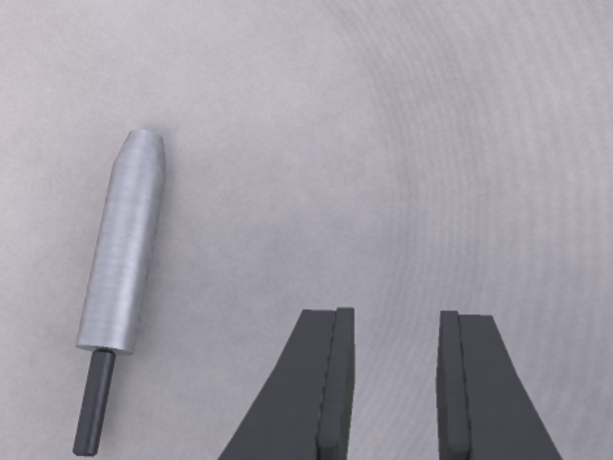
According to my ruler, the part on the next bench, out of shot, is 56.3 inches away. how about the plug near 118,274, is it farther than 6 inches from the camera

No.

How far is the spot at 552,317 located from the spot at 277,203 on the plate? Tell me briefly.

approx 2.2 inches

